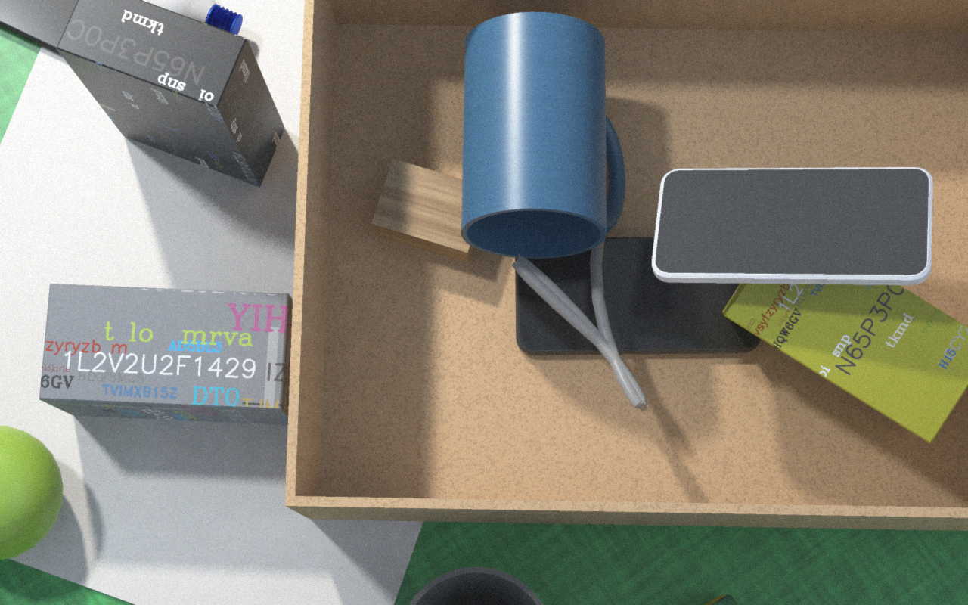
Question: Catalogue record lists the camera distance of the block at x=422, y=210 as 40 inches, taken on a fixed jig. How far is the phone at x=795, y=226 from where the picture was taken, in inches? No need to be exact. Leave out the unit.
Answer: 36

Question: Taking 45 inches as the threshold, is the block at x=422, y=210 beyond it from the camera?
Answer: No.

